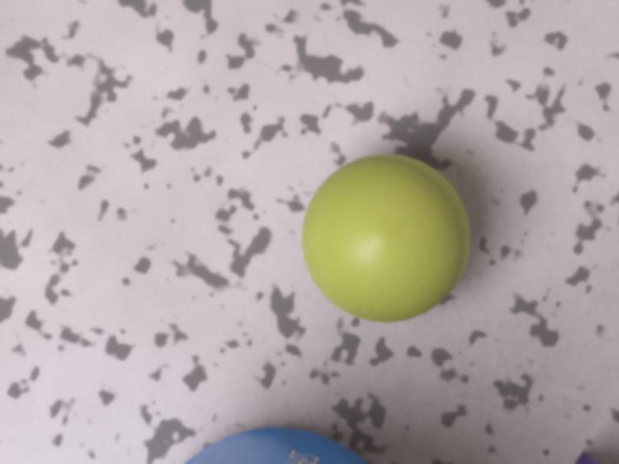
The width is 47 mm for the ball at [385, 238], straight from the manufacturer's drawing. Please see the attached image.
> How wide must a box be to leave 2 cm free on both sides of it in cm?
8.7 cm
